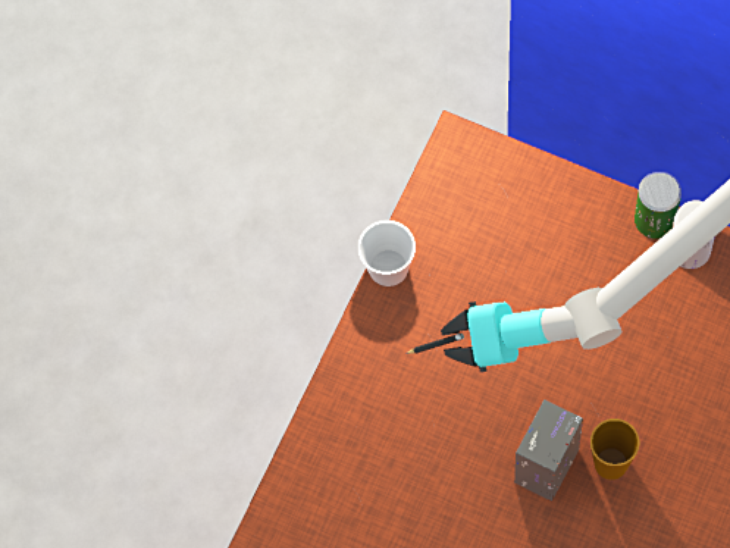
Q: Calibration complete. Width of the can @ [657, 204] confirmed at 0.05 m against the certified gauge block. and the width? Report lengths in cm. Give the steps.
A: True size = 5.0 cm (as stated)
Answer: 5.0 cm
